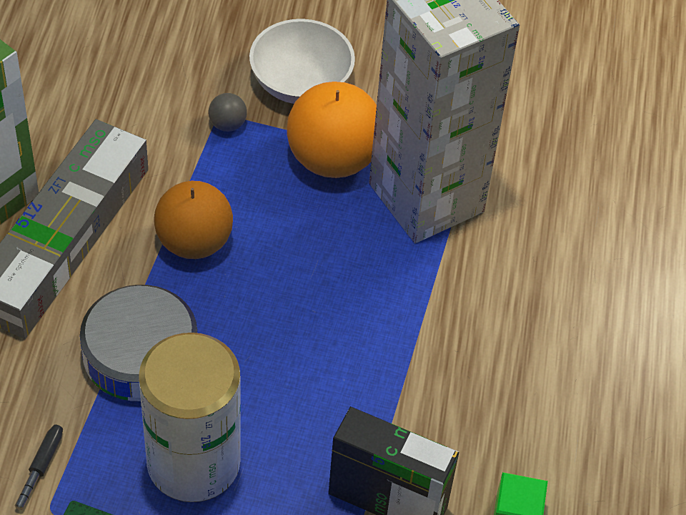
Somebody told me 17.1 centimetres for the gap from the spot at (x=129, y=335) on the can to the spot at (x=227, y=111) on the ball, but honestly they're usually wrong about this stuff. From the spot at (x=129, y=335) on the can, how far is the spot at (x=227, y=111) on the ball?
23.1 centimetres
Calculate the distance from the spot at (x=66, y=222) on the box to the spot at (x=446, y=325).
29.8 centimetres
